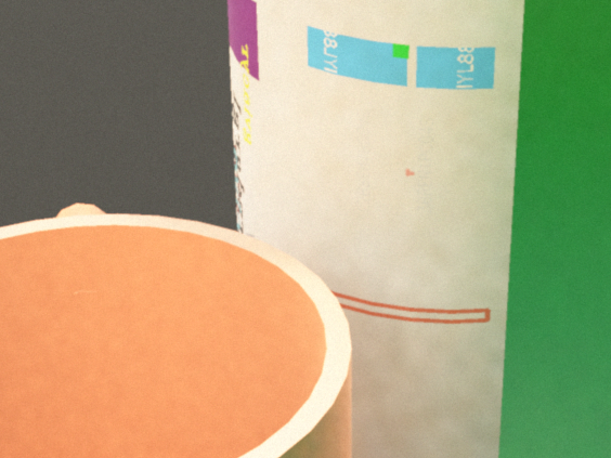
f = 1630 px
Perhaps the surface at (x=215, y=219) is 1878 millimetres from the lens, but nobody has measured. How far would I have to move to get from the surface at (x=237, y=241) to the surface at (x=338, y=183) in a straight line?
16 millimetres.
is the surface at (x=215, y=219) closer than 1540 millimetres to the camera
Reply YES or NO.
NO.
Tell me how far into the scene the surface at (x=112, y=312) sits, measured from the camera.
235 millimetres.
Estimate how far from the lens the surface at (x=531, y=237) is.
138 millimetres.
